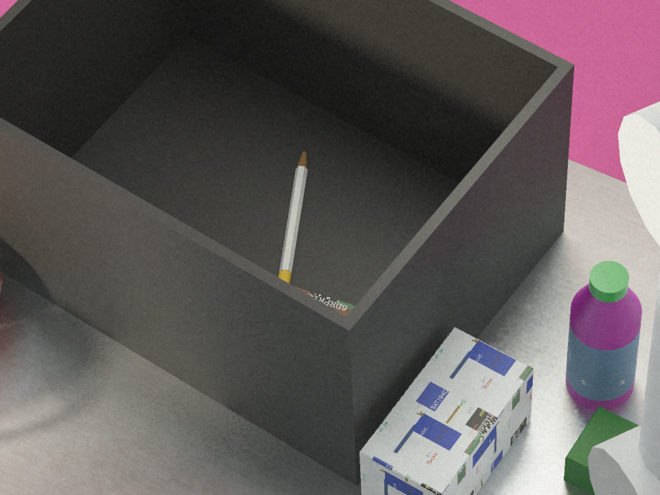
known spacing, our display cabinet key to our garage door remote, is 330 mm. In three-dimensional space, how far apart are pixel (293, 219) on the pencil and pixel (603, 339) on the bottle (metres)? Close to 0.32 m.
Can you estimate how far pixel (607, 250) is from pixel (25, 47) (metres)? Looks like 0.51 m.
